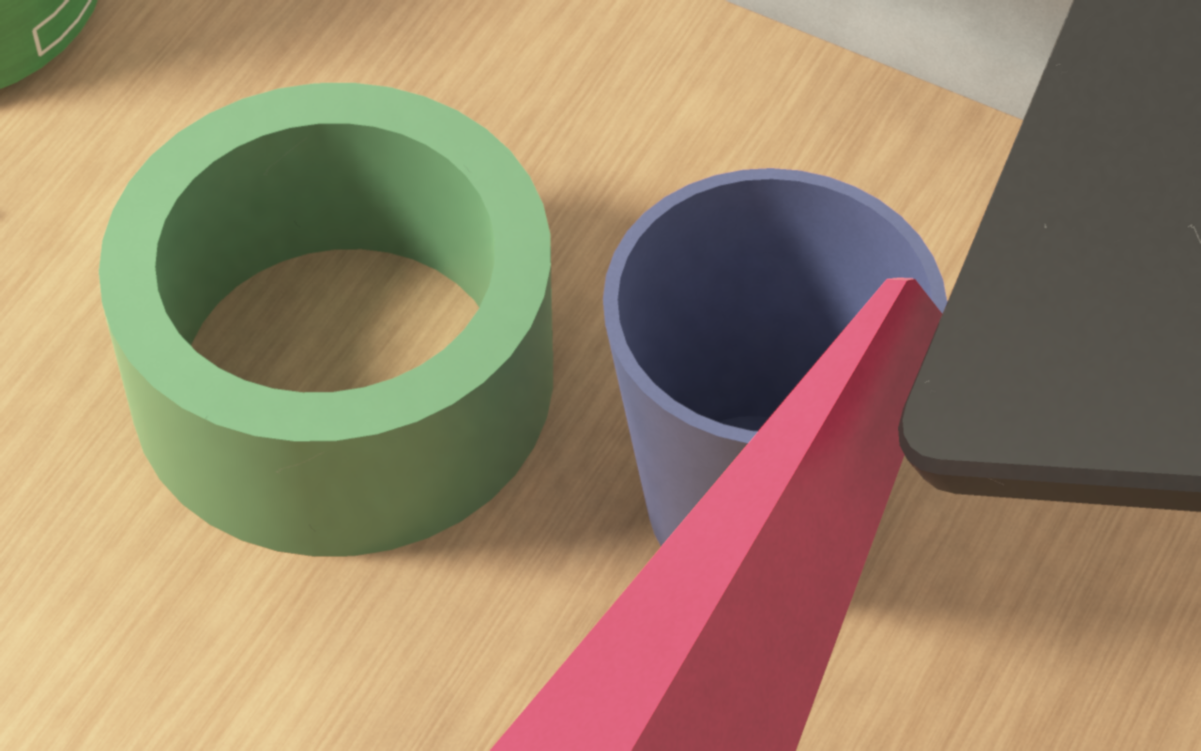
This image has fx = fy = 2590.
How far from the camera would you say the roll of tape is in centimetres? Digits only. 62.3
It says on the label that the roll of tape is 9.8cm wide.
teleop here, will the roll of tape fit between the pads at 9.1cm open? No
